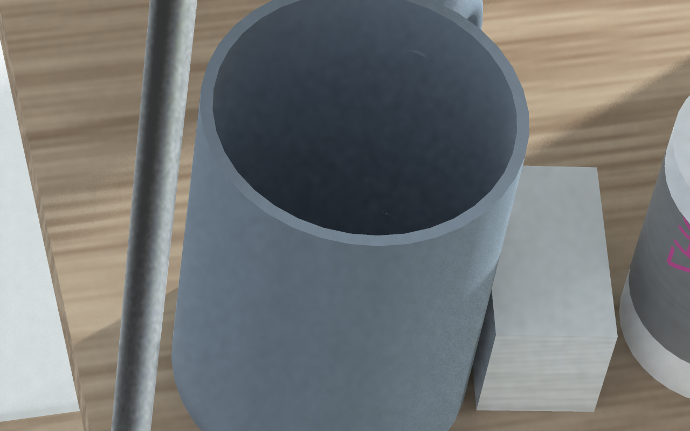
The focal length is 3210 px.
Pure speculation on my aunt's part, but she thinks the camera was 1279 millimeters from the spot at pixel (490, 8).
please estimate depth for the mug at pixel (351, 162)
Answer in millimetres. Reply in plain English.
In camera coordinates, the mug at pixel (351, 162) has a depth of 845 millimeters.

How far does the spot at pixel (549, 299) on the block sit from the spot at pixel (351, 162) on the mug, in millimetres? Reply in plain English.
The spot at pixel (351, 162) on the mug and the spot at pixel (549, 299) on the block are 64 millimeters apart.

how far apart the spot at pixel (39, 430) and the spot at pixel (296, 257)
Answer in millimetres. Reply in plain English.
The distance from the spot at pixel (39, 430) to the spot at pixel (296, 257) is 401 millimeters.

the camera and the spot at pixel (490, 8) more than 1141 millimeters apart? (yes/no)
No.

